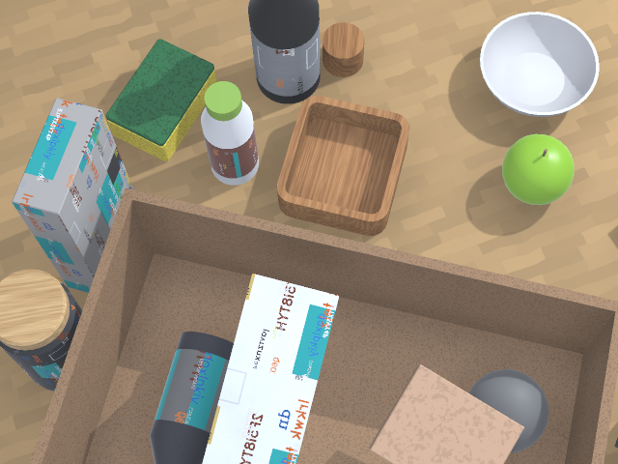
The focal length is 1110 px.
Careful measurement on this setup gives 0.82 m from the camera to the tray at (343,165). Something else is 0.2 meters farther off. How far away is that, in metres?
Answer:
That would be 1.02 meters.
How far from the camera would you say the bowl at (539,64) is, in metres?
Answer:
It's 0.849 meters away.
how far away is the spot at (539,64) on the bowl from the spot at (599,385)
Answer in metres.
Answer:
0.283 meters
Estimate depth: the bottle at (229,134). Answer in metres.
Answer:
That's 0.749 meters.
